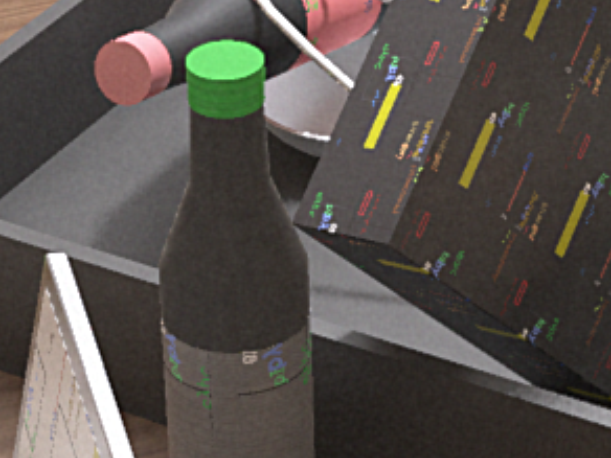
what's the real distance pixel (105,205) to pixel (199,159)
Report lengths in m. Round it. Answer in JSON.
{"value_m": 0.3}
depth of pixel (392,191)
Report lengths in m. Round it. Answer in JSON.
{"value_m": 1.4}
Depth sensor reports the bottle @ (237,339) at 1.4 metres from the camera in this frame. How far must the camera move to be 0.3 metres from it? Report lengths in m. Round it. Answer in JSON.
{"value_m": 1.1}
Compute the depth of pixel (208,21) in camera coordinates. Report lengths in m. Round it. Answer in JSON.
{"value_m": 1.6}
